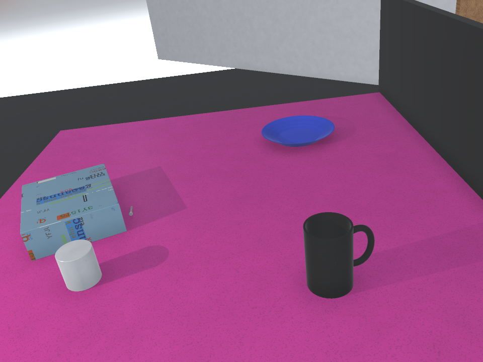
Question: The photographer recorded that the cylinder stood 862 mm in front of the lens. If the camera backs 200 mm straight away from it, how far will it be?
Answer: 1062 mm

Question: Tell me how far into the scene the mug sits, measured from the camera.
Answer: 744 mm

